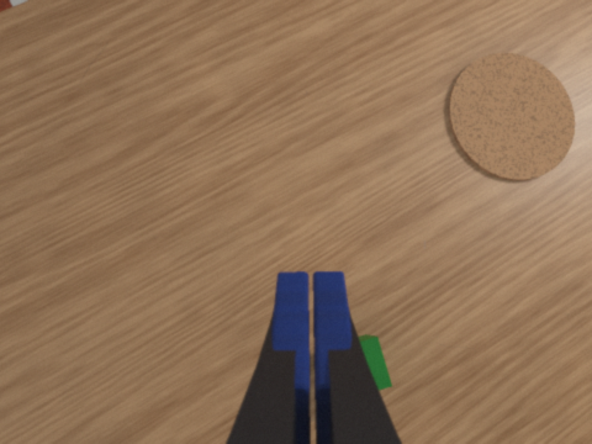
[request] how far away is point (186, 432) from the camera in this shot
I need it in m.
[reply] approx. 0.34 m
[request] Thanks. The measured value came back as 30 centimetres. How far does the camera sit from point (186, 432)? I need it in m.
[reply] 0.3 m
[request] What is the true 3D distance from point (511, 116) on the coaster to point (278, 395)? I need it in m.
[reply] approx. 0.337 m
